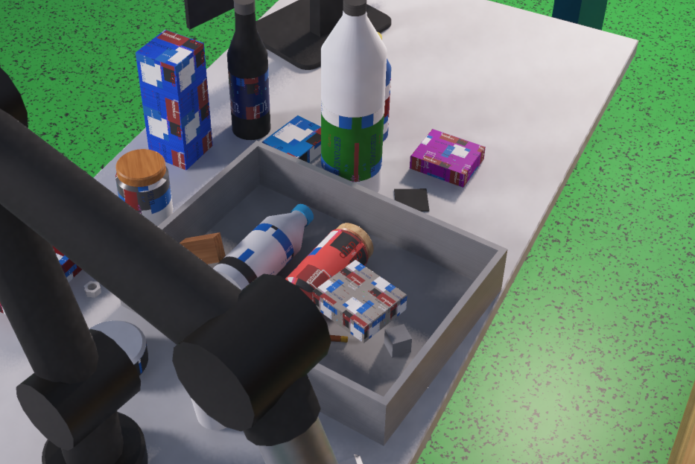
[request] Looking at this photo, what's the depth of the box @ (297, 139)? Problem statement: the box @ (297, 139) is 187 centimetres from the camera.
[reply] 187 centimetres
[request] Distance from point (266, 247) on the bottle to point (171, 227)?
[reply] 15 centimetres
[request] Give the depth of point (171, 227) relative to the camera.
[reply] 164 centimetres
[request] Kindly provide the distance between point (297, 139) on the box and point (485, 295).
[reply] 47 centimetres
